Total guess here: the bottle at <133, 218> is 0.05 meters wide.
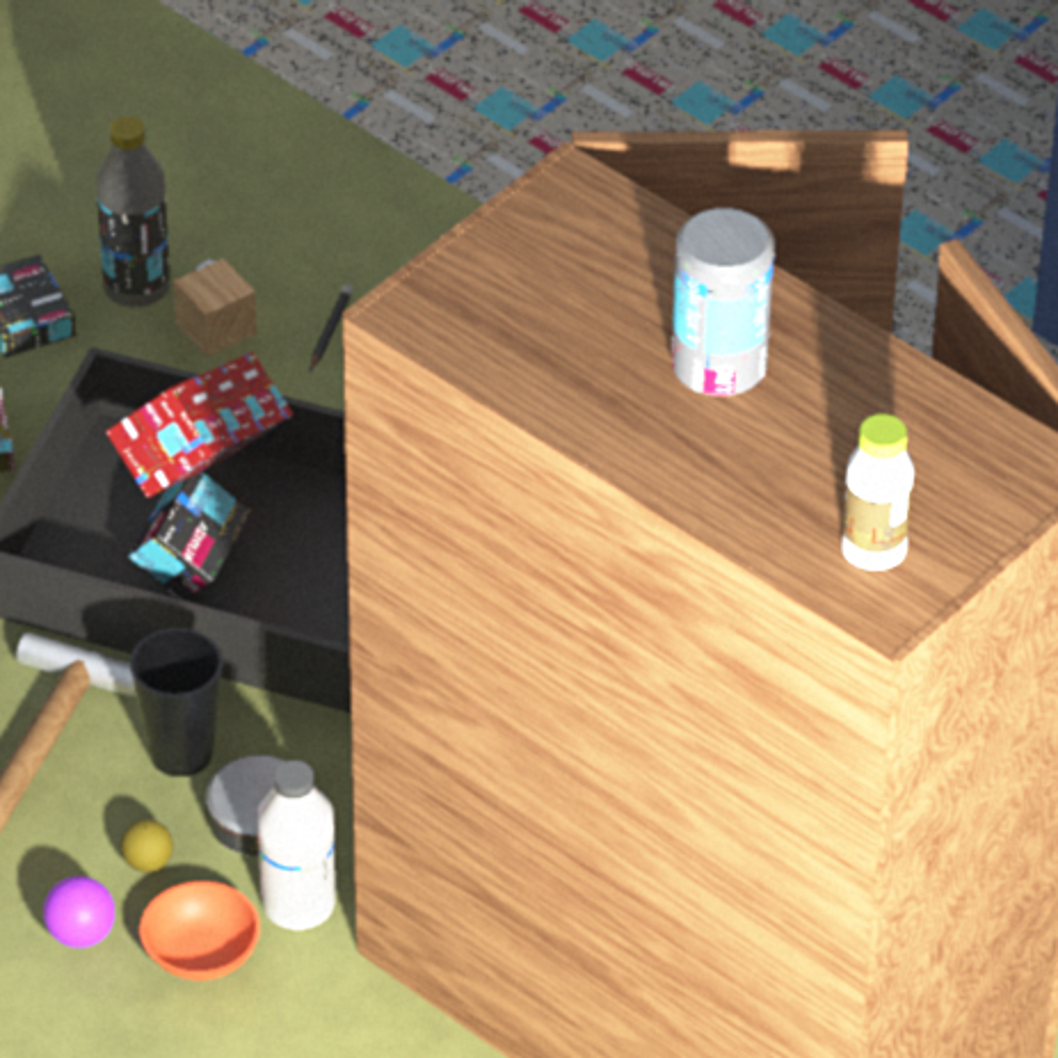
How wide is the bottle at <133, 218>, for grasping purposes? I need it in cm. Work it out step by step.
Depth ~ 471.0 cm
Edge pixels: (100, 213), (166, 209)
Span in the image = sqrt((166 - 100)**2 + (213 - 209)**2) = 66 px
Focal length ~ 5360 px
Actual span = depth * span in the image / focal length = 471.0 * 66 / 5360 = 5.8 cm
